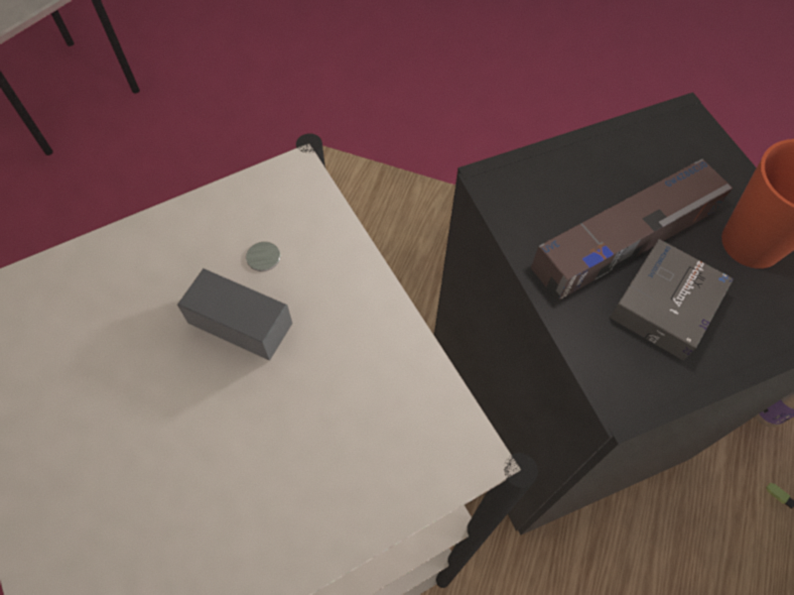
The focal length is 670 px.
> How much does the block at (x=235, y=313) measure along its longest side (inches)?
2.6 inches
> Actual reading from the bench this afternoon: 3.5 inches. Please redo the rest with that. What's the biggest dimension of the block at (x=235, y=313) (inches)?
3.5 inches
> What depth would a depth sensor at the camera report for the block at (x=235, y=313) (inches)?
21.5 inches
